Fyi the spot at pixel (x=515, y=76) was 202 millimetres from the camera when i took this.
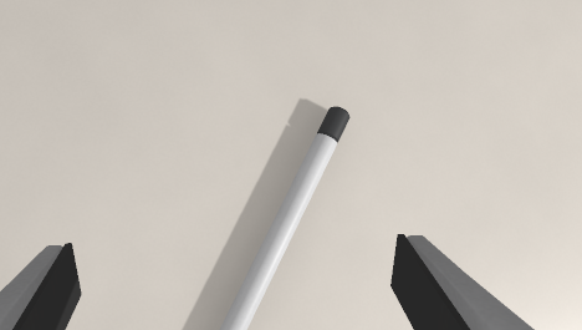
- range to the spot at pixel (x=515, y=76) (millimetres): 202
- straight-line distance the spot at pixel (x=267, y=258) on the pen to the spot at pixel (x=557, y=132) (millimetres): 127
